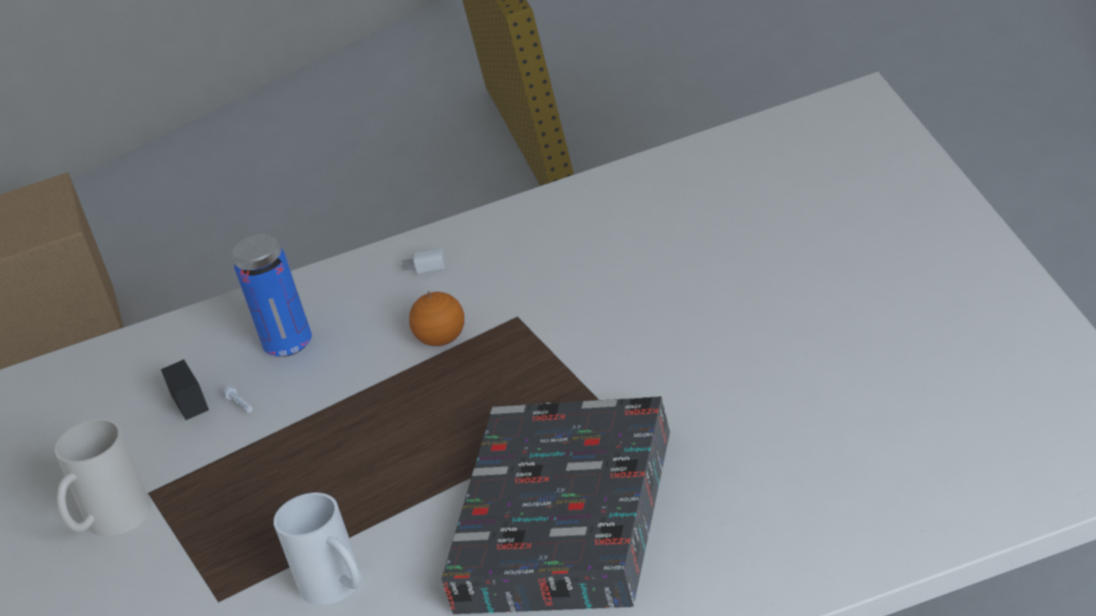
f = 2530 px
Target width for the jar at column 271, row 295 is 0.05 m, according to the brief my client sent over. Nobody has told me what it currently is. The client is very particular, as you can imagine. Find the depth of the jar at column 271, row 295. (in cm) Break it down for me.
Physical span ~ 6.2 cm
Opposite edges: (246, 304), (295, 287)
Apparent span = sqrt((295 - 246)**2 + (304 - 287)**2) = 52 px
Distance = focal length * physical span / apparent span = 2530 * 6.2 / 52 = 301.7 cm
